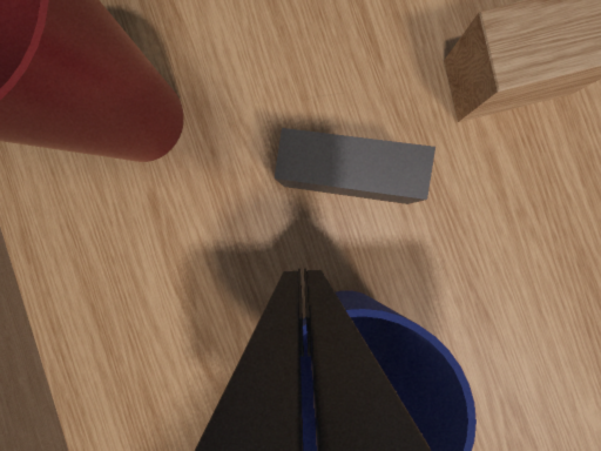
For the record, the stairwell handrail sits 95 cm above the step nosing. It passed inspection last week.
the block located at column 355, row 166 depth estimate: 16 cm
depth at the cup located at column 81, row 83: 11 cm
